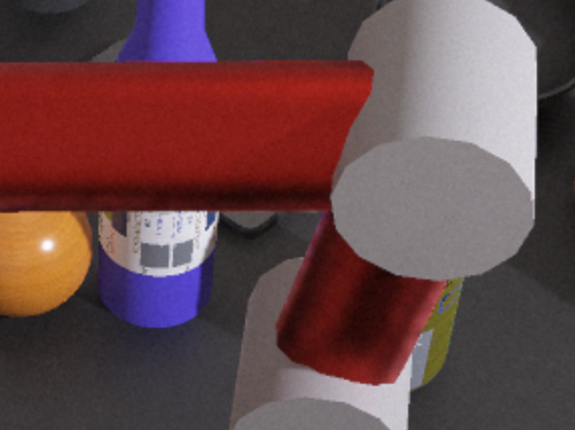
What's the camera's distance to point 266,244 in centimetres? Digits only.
110.1
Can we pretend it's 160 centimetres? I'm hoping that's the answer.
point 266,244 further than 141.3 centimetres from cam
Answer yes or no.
no
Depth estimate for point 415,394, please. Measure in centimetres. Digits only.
103.6
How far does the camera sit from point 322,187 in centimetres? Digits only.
68.7
